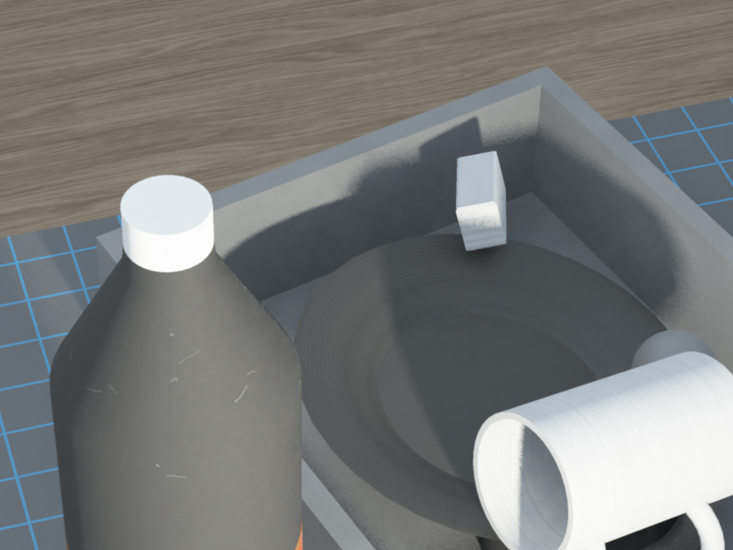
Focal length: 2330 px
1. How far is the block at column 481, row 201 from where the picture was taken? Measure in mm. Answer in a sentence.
It's 1111 mm away.
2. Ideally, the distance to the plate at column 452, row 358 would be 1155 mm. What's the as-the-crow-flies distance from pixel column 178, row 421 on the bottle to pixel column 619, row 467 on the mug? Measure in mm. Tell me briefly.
About 245 mm, straight-line.
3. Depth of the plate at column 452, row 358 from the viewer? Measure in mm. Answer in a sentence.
It's about 1091 mm away.
